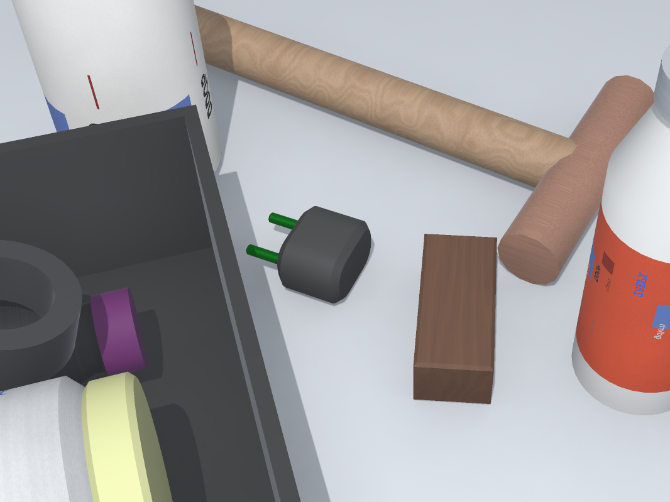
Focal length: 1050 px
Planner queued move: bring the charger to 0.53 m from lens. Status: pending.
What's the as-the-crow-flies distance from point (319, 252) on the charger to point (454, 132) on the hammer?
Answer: 0.091 m
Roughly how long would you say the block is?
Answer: 0.066 m
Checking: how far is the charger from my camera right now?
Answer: 0.405 m
